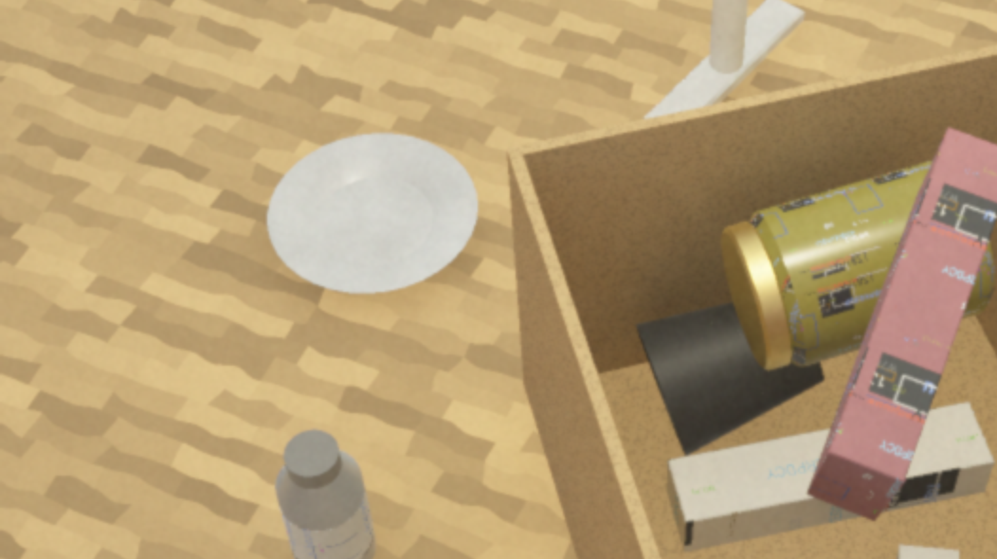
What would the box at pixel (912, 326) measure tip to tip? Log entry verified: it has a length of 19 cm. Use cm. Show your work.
Actual span ≈ 19.0 cm (as stated)
No estimate is needed, so the answer is 19.0 cm.
